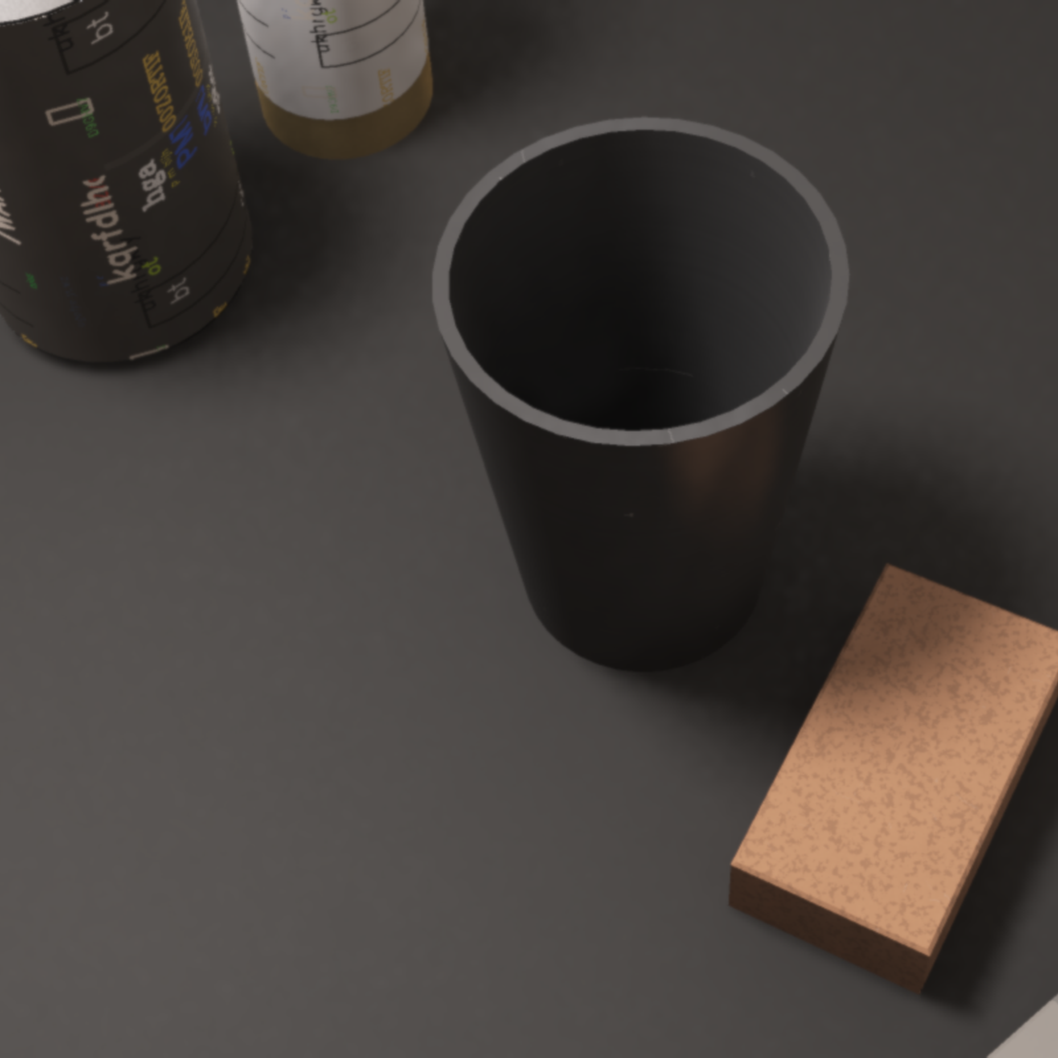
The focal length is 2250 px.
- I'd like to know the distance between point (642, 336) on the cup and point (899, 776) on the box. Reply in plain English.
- roughly 4.1 inches
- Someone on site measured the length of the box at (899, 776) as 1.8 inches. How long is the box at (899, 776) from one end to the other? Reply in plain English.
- No need to estimate: it's 1.8 inches.
